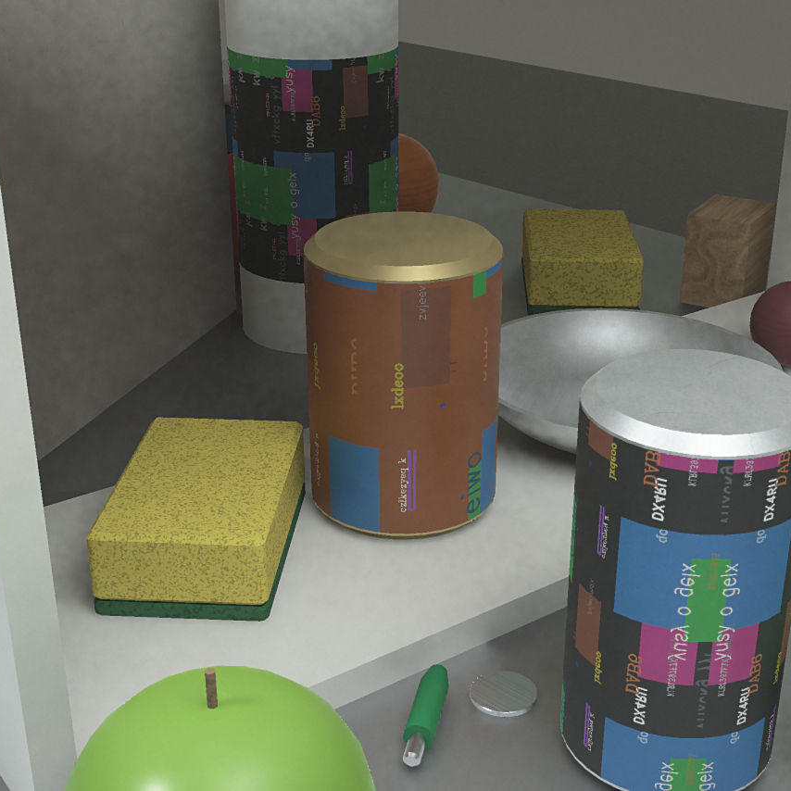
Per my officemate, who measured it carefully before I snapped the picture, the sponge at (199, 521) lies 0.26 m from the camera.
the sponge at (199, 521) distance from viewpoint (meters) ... 0.26
